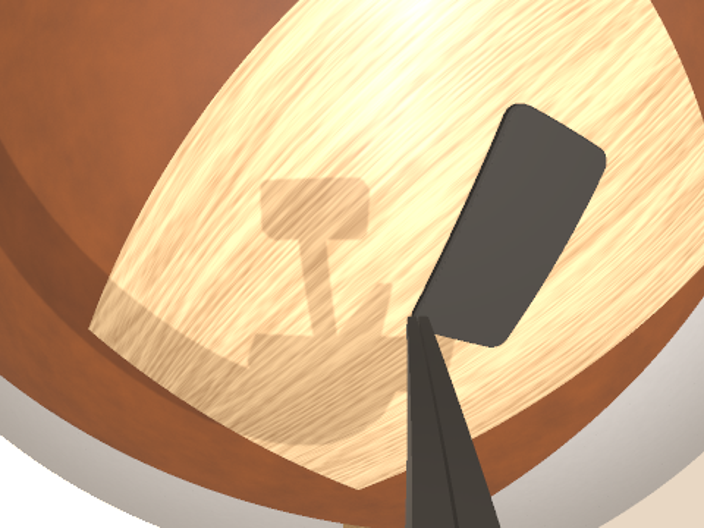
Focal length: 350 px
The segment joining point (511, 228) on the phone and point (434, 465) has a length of 148 millimetres.
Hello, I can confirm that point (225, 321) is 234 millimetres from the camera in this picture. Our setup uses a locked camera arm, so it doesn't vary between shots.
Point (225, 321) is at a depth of 234 millimetres.
